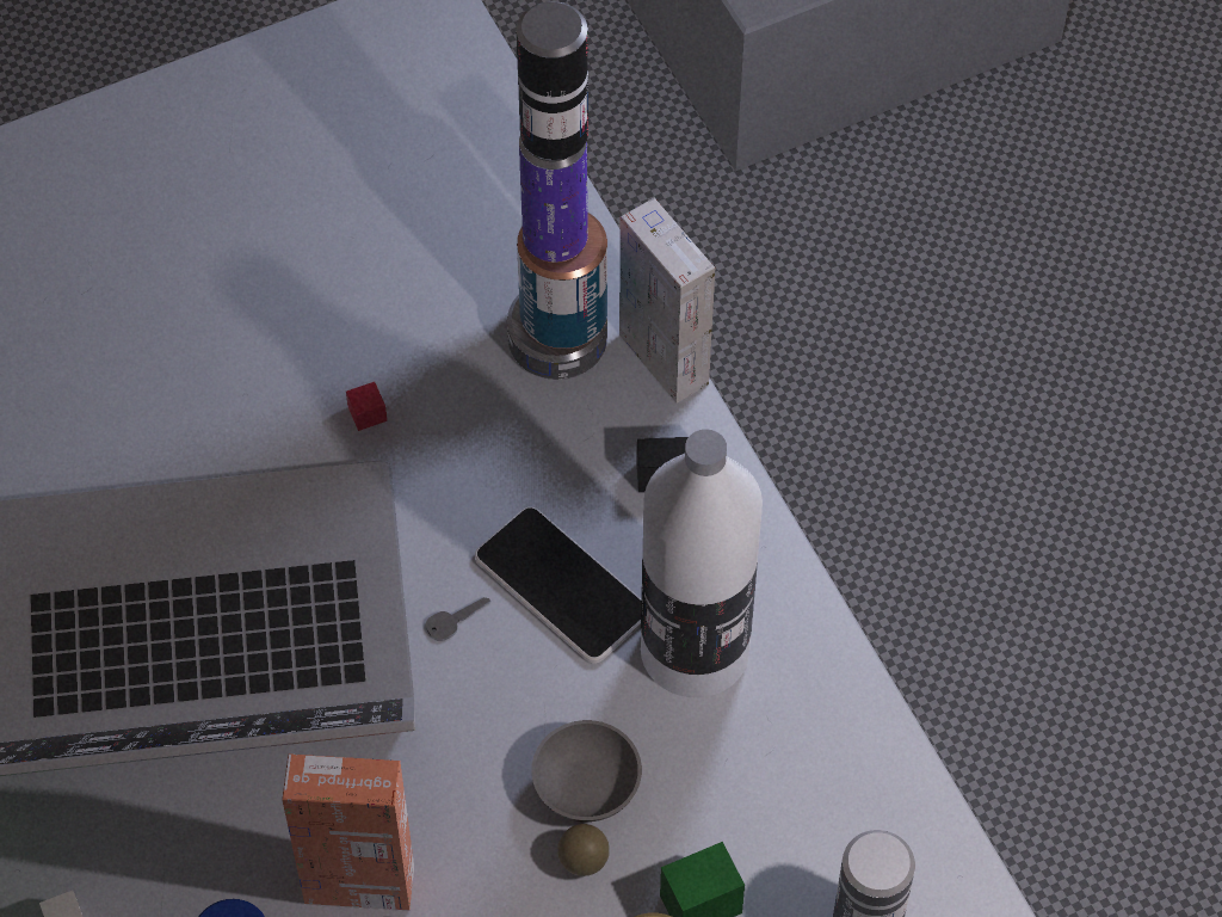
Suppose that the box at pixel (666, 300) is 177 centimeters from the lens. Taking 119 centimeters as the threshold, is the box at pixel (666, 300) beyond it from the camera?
Yes.
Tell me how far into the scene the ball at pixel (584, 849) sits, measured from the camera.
166 centimeters.
